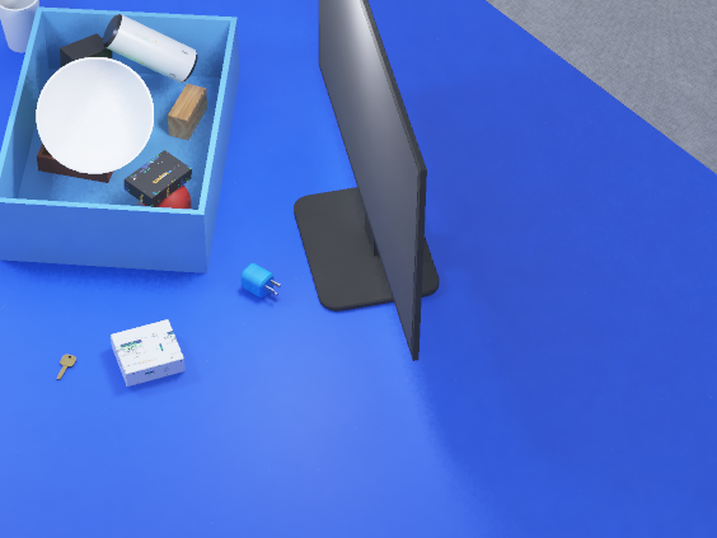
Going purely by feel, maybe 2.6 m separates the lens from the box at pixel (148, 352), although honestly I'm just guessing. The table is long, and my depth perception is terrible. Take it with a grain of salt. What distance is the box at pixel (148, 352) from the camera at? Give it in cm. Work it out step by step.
True span ~ 8.4 cm
Opposite edges: (117, 361), (177, 344)
Apparent span = sqrt((177 - 117)**2 + (361 - 344)**2) = 62 px
Focal length ~ 2340 px
Depth = focal length * true span / apparent span = 2340 * 8.4 / 62 = 317.0 cm
